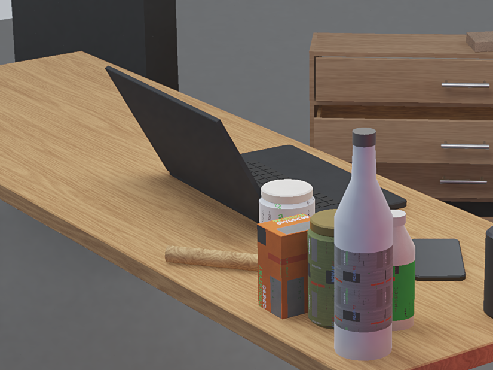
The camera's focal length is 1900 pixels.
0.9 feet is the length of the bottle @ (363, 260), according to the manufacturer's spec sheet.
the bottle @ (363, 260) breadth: 0.2 feet
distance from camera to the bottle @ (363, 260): 7.1 feet
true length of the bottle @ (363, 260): 0.9 feet
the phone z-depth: 8.2 feet
